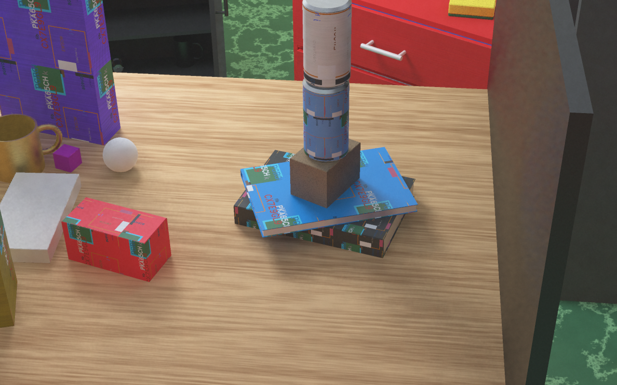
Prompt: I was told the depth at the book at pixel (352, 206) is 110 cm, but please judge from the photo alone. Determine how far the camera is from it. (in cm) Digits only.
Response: 150

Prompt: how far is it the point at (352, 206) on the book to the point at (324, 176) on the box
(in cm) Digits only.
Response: 7

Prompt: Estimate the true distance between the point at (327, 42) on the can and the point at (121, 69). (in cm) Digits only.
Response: 211

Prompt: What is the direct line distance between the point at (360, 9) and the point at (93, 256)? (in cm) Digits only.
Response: 107

